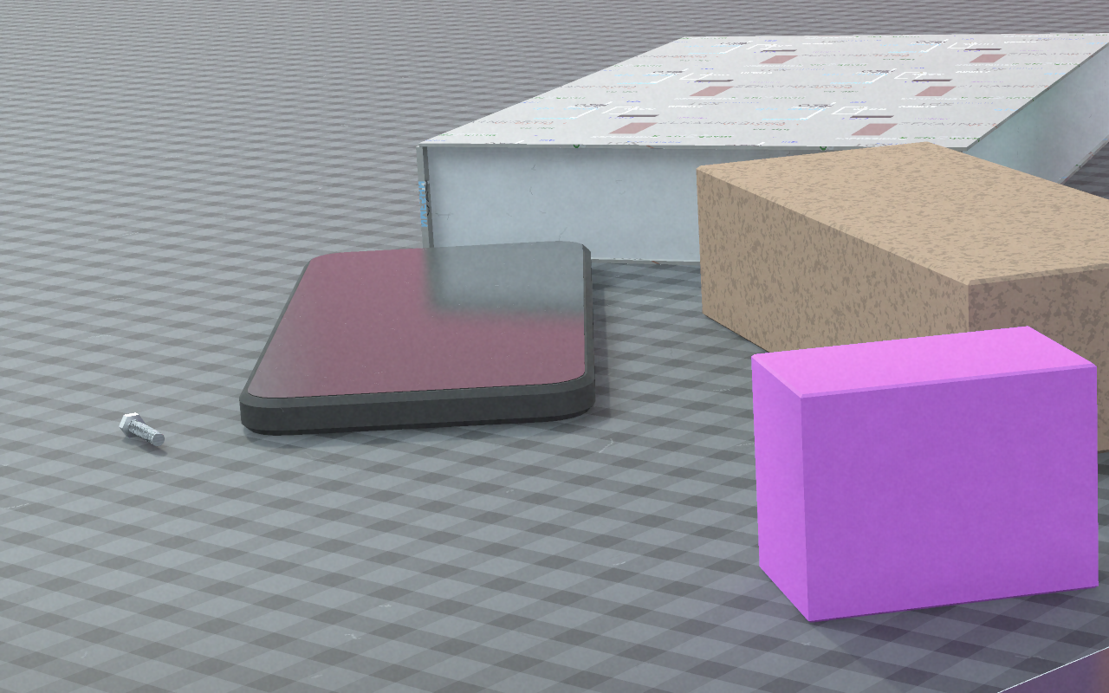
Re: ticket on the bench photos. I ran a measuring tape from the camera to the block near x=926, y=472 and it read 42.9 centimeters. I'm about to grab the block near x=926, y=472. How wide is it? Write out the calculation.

Distance: about 42.9 cm (as stated)
Edges: (756, 491), (1097, 456)
Size in pixels = sqrt((1097 - 756)^2 + (491 - 456)^2) = 343 px
Focal length: about 2590 px
Physical size = distance * size in pixels / focal length = 42.9 * 343 / 2590 = 5.7 cm
